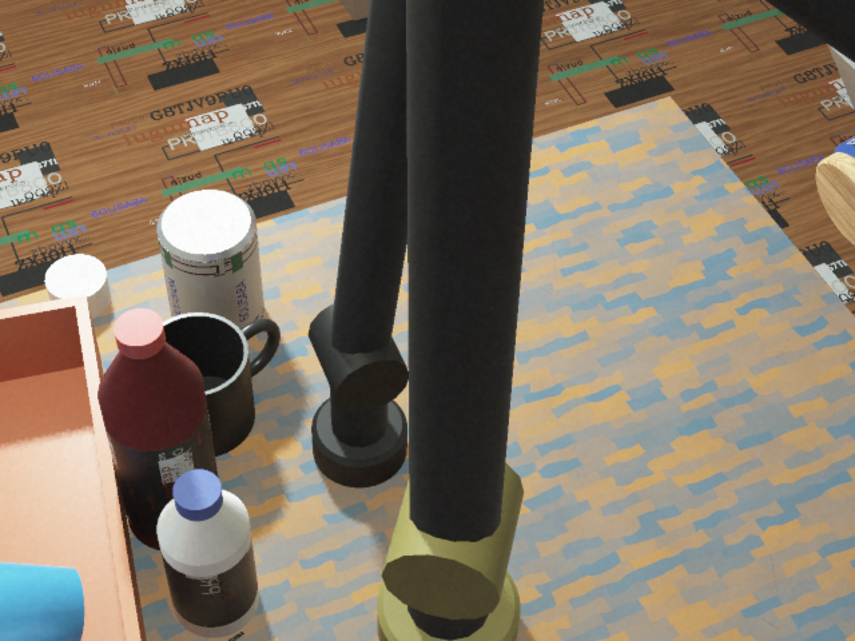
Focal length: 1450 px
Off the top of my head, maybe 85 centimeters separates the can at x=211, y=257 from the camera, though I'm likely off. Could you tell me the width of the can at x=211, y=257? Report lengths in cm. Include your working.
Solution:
Depth ≈ 109.2 cm
Opposite edges: (163, 265), (259, 256)
Apparent span = √((259 - 163)² + (265 - 256)²) = 96 px
Real span = depth · apparent span / focal length = 109.2 · 96 / 1450 = 7.2 cm
